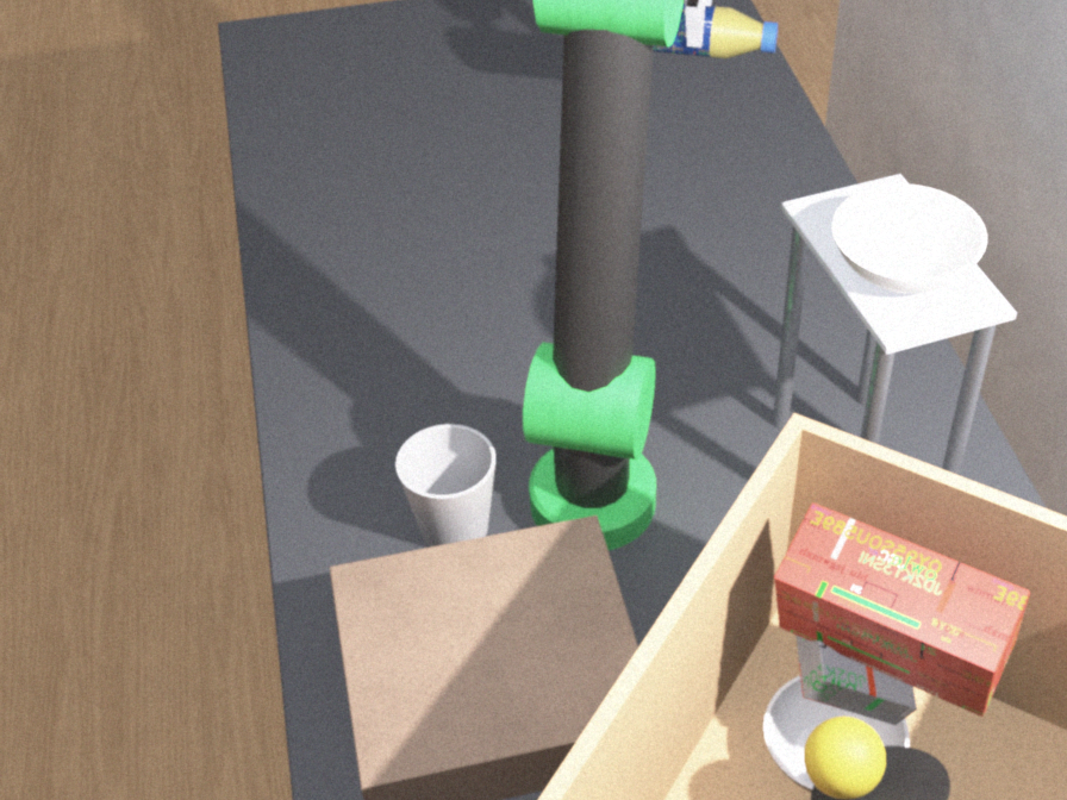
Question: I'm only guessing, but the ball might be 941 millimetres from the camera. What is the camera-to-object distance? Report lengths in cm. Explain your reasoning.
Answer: True size ≈ 5.5 cm
Opposite edges: (804, 758), (885, 758)
Size in the image = 885 − 804 = 81 px
Focal length ≈ 1460 px
Distance from the camera = focal length × true size ÷ size in the image = 1460 × 5.5 ÷ 81 = 99.1 cm
